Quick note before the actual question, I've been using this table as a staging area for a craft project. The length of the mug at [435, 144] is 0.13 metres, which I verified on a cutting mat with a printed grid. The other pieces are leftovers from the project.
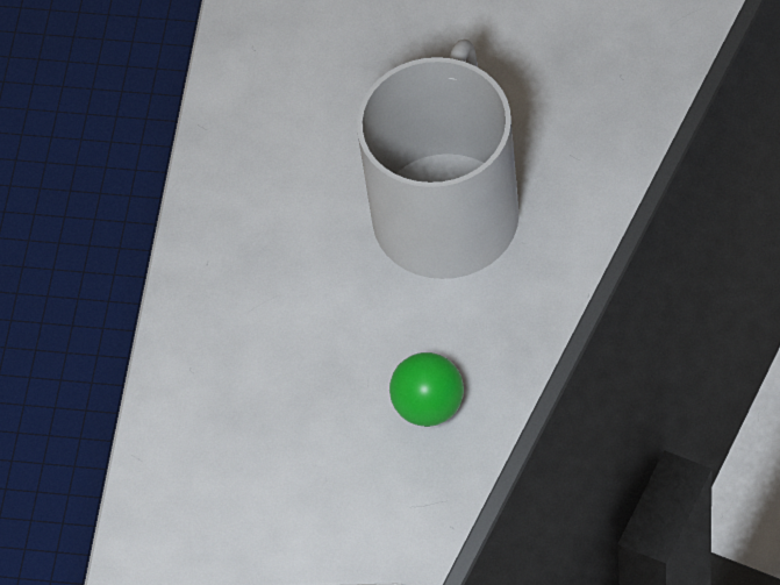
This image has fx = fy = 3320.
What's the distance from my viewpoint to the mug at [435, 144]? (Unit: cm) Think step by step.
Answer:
True size = 13.0 cm (from the question)
Endpoints: (423, 58), (458, 276)
Size in the image = √((458 - 423)² + (276 - 58)²) = 221 px
Distance = focal length × true size / size in the image = 3320 × 13.0 / 221 = 195.3 cm
